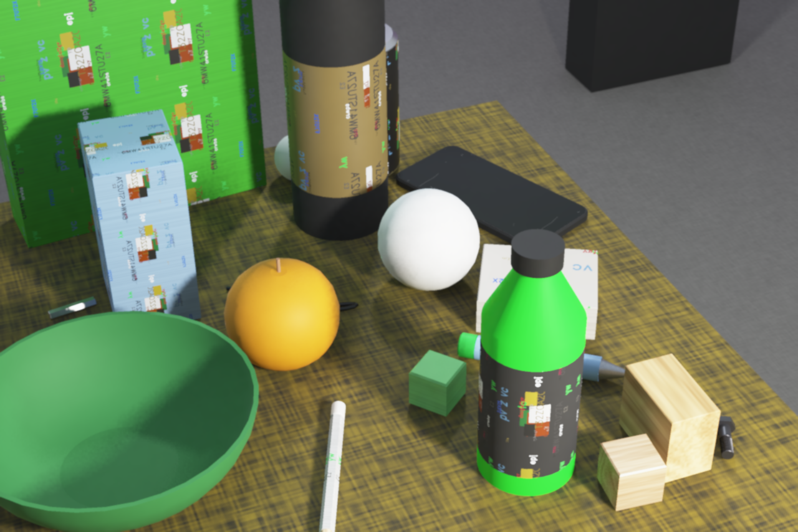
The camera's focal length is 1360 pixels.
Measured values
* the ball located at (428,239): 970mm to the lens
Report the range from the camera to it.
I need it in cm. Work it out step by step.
Distance from the camera: about 97.0 cm (as stated)
There's nothing to calculate: the depth is 97.0 cm.
